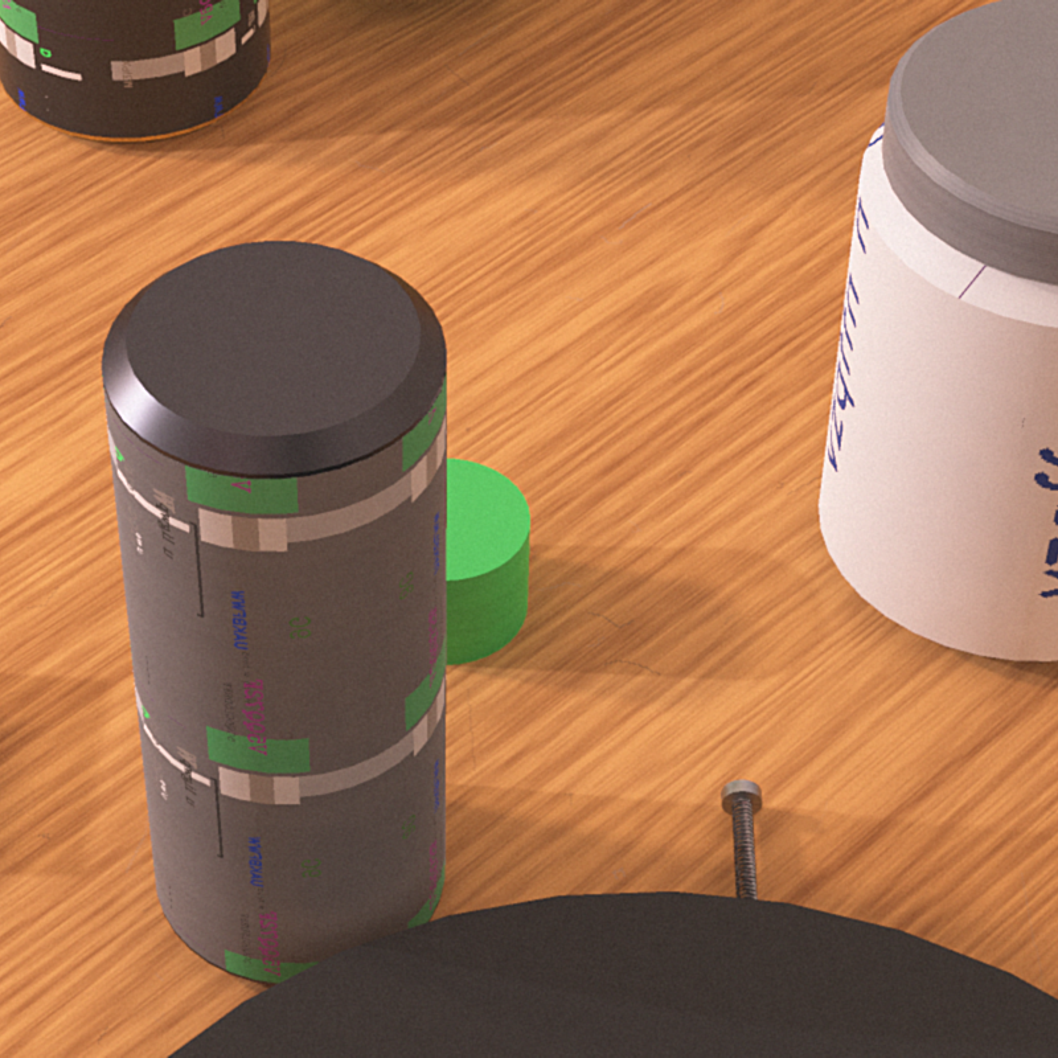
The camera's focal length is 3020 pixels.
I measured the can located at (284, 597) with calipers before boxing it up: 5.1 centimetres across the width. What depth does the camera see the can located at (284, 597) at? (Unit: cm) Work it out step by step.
Actual size = 5.1 cm (given)
Opposite edges: (127, 612), (446, 612)
Apparent size = 446 - 127 = 319 px
Distance from the camera = focal length · actual size / apparent size = 3020 · 5.1 / 319 = 48.3 cm
